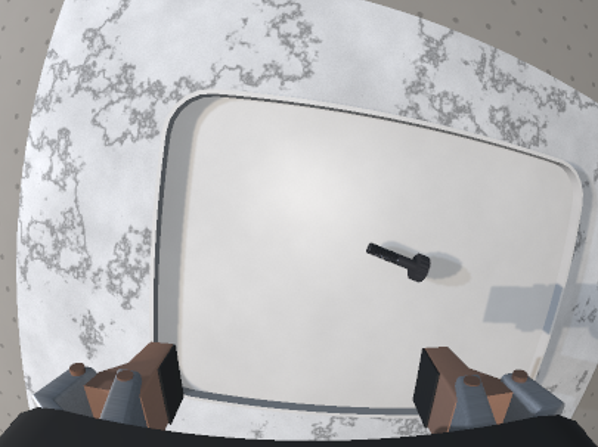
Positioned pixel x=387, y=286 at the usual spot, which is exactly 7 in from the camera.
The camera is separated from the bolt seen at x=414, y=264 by 7 in.
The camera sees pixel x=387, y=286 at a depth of 7 in.
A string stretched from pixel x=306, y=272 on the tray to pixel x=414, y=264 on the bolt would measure 2 in.
